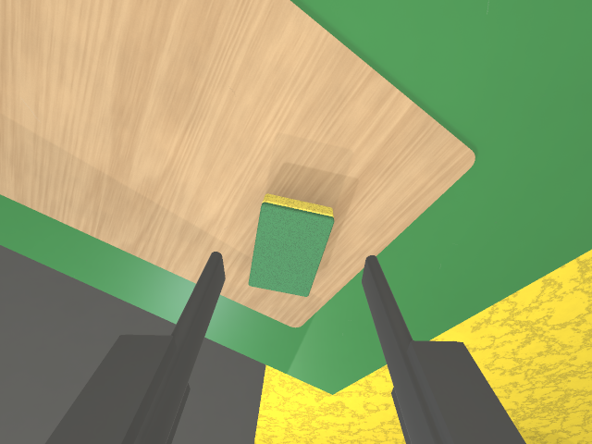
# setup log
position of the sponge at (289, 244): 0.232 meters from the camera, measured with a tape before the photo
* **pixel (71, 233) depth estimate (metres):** 0.27
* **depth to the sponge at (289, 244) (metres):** 0.232
